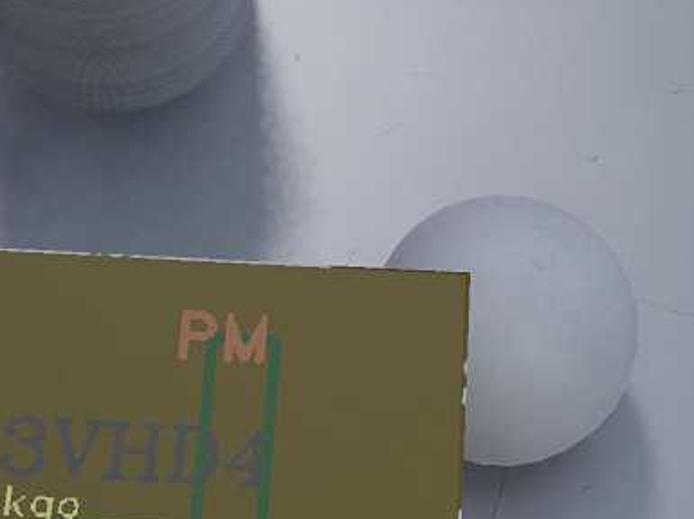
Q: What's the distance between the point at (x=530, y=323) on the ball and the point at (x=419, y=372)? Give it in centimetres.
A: About 15.7 centimeters.
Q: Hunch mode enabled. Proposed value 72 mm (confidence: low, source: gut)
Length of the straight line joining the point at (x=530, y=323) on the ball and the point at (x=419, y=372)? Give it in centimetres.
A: About 15.7 centimeters.
